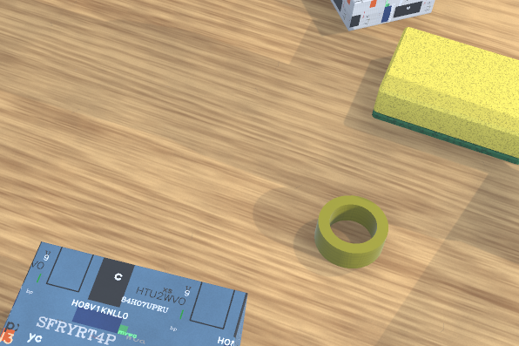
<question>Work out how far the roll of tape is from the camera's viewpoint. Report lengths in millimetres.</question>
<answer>649</answer>
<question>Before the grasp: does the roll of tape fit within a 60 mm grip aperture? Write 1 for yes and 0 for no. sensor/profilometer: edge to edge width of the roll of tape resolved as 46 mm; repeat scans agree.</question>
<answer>1</answer>
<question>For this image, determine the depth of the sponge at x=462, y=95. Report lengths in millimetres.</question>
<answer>677</answer>
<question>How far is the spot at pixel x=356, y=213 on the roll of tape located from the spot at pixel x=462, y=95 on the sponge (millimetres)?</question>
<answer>124</answer>
